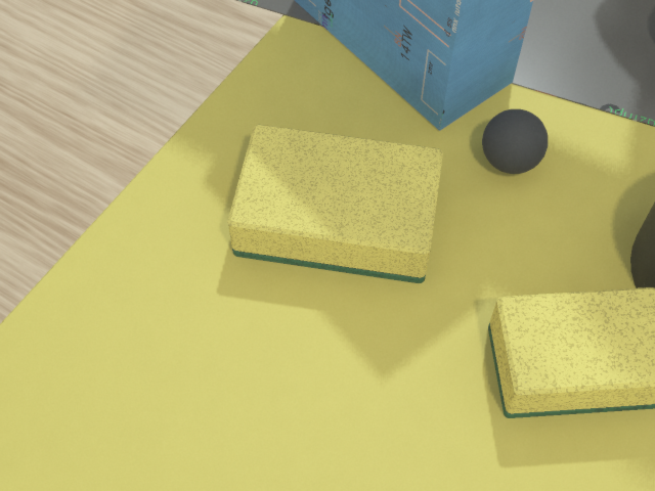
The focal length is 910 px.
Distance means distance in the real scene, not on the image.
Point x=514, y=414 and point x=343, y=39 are 28.4 centimetres apart.
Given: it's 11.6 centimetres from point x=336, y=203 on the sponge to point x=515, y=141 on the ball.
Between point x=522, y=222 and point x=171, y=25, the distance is 115.1 centimetres.
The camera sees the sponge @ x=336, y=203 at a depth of 52.1 centimetres.
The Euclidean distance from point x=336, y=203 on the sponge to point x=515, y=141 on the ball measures 11.6 centimetres.
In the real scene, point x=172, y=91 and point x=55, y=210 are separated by 28.1 centimetres, point to point.
